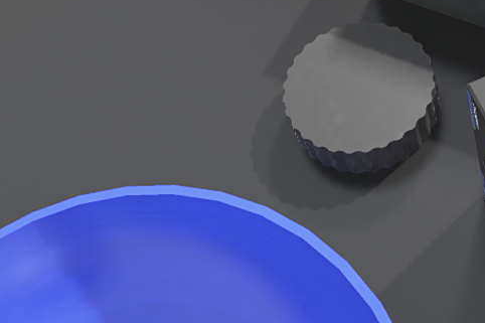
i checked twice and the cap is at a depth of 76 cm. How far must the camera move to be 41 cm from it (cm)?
35 cm
